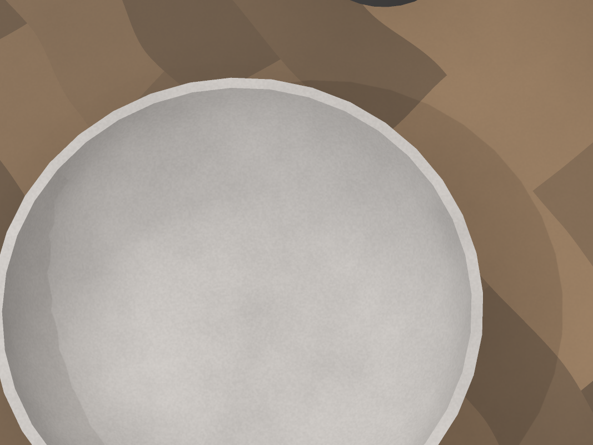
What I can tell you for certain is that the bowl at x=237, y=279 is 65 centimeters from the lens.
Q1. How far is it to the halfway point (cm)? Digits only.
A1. 32.5

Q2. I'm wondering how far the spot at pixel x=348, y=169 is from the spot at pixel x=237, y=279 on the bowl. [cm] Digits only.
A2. 5.1

